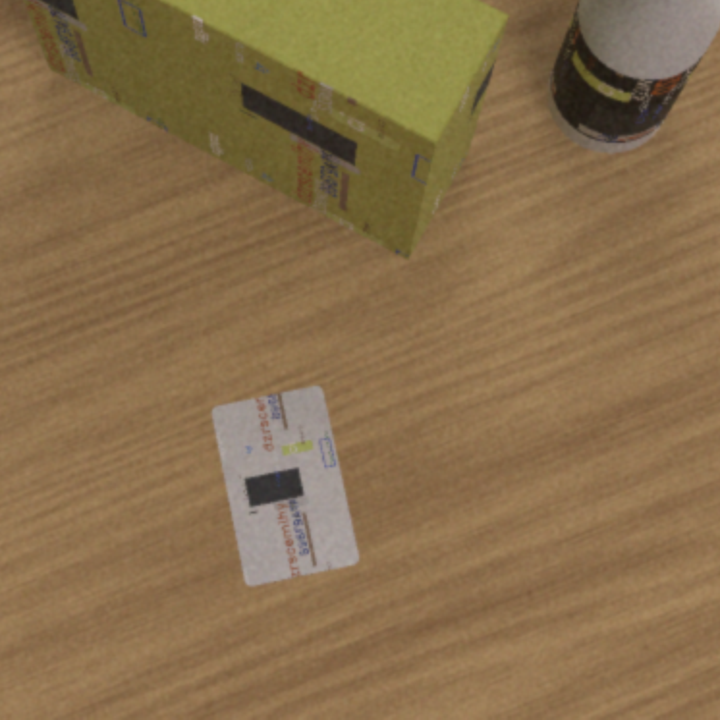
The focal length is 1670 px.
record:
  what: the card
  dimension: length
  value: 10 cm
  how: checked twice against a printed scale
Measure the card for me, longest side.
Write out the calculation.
Real span = 10.0 cm (as stated)
Answer: 10.0 cm
